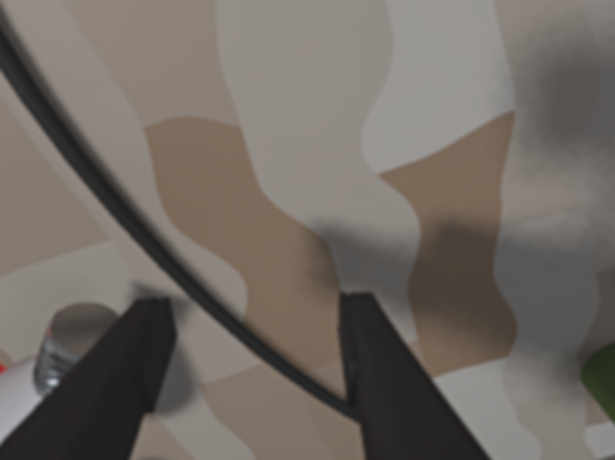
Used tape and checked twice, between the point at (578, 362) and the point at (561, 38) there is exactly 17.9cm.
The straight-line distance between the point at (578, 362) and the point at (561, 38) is 17.9cm.
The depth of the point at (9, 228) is 15.5cm.
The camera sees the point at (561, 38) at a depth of 13.2cm.
